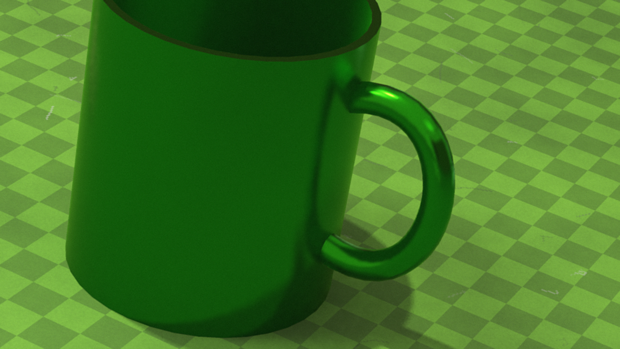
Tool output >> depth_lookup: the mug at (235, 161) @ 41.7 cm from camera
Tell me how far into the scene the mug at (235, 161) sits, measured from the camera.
41.7 cm
